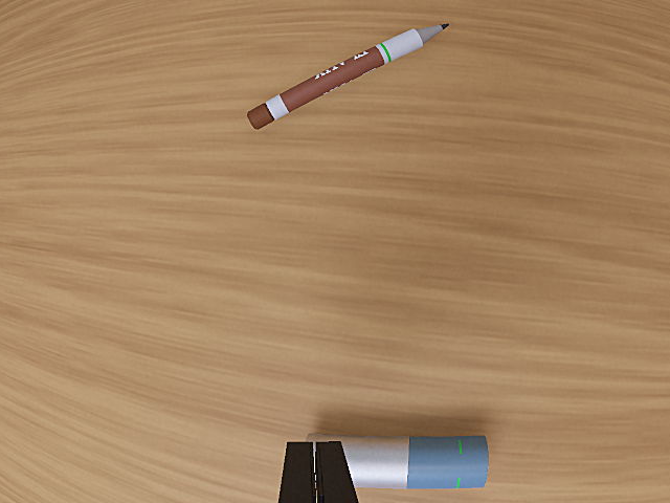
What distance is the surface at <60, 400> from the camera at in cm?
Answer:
19 cm.
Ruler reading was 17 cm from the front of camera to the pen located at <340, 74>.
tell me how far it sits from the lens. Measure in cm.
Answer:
17 cm.
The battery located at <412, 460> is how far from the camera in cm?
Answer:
14 cm.
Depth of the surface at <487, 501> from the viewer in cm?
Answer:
15 cm.
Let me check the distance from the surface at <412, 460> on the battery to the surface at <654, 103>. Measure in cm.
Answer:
19 cm.
